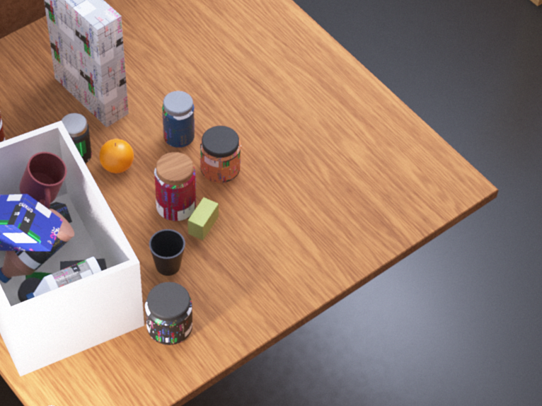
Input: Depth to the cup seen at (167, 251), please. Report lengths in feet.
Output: Approximately 9.4 ft.
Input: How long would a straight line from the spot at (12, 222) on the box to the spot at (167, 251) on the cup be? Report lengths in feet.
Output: Approximately 1.3 ft.
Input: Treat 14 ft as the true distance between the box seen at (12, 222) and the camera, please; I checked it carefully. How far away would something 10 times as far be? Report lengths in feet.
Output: 140 ft.
